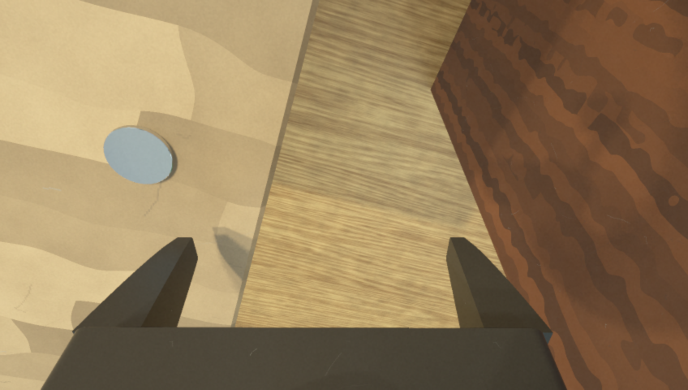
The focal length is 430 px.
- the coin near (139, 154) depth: 0.154m.
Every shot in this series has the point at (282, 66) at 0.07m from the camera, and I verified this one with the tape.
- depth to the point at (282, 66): 0.07m.
